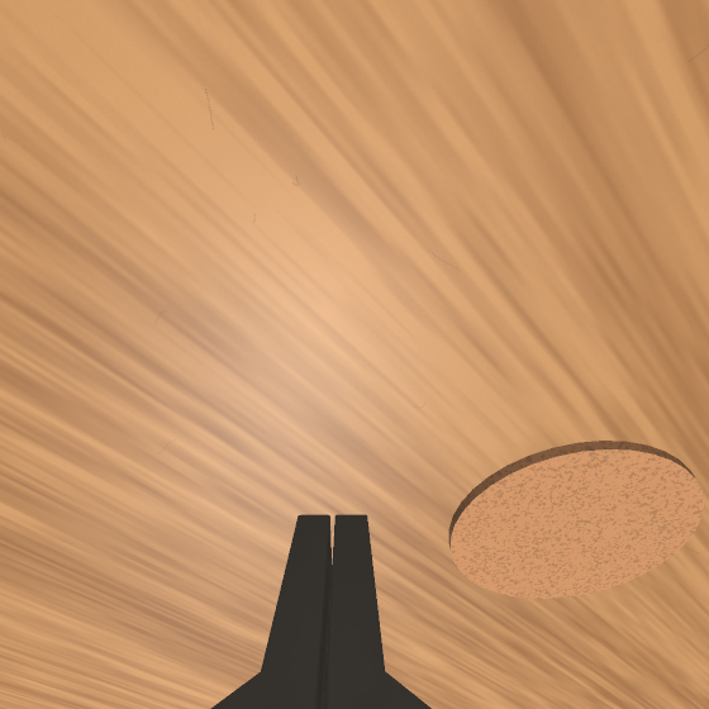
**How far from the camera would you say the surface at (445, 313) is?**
Relative to the camera, the surface at (445, 313) sits at a depth of 156 millimetres.

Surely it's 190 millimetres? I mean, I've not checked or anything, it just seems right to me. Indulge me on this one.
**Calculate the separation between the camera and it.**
The surface at (445, 313) has a depth from the camera of 156 millimetres.

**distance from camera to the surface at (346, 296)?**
The distance from the camera to the surface at (346, 296) is 152 millimetres.

